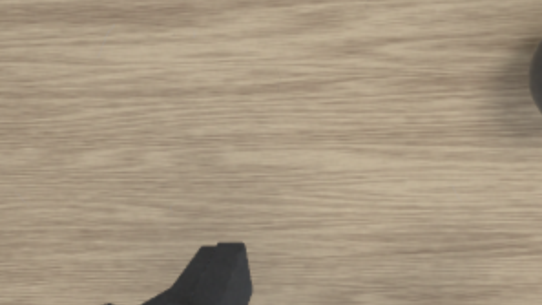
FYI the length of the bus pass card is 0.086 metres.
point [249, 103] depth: 0.21 metres
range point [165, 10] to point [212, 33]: 0.02 metres
